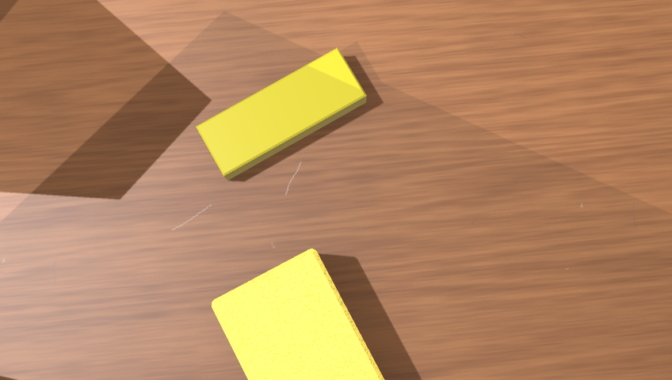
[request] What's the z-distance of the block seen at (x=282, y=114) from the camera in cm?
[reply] 39.6 cm
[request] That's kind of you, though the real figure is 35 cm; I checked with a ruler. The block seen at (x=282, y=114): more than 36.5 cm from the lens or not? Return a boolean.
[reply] False
